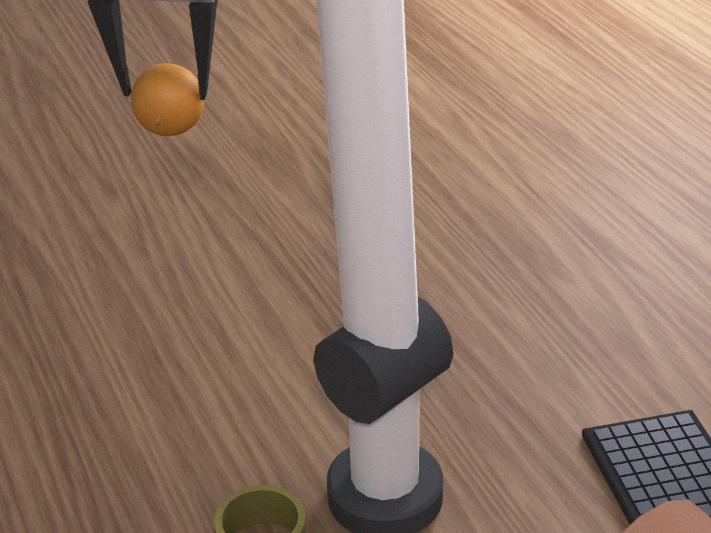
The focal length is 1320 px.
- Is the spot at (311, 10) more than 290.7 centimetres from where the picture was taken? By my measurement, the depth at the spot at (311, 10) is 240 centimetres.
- Nope
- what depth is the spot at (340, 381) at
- The depth is 126.6 centimetres.
